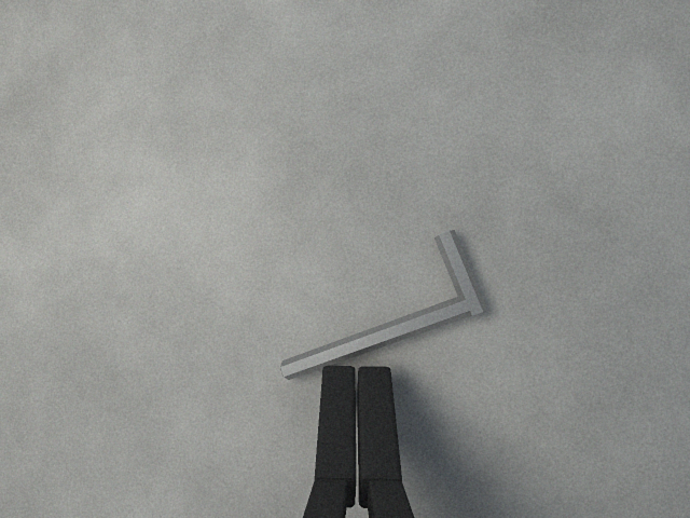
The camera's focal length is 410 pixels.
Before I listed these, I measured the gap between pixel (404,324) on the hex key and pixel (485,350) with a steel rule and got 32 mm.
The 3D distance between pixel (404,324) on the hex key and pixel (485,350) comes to 32 mm.
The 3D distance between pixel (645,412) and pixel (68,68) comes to 303 mm.
